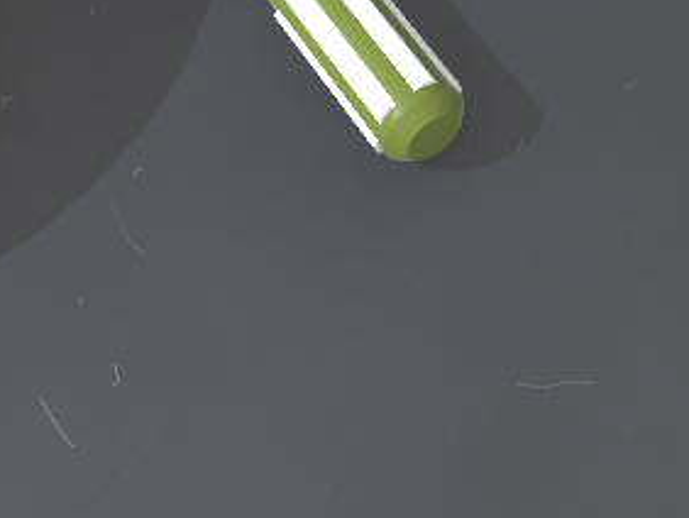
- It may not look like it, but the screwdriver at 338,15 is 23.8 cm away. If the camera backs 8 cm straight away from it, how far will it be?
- 31.8 cm
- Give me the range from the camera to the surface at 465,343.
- approximately 22.7 cm
